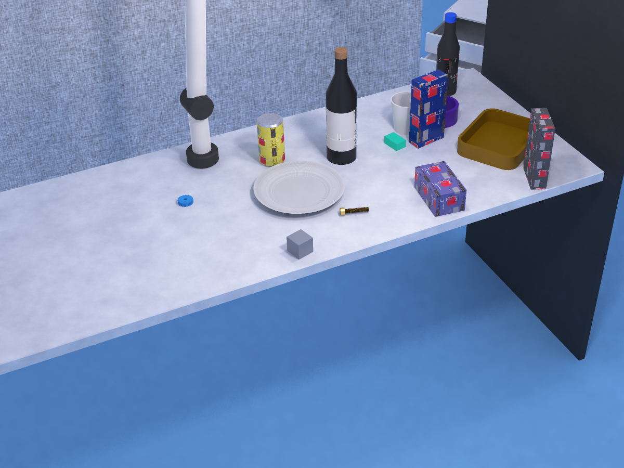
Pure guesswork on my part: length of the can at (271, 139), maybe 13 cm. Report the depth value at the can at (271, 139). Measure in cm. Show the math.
True span ≈ 13.3 cm
Edges: (269, 113), (272, 166)
Span in pixels = sqrt((272 - 269)^2 + (166 - 113)^2) = 53 px
Focal length ≈ 970 px
Distance from the camera = focal length * true span / span in pixels = 970 * 13.3 / 53 = 243.4 cm
